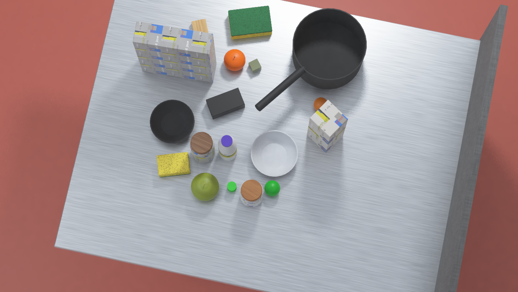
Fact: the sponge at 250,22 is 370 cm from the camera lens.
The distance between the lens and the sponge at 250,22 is 370 cm.
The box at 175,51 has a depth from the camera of 344 cm.
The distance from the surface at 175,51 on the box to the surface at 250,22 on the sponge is 34 cm.
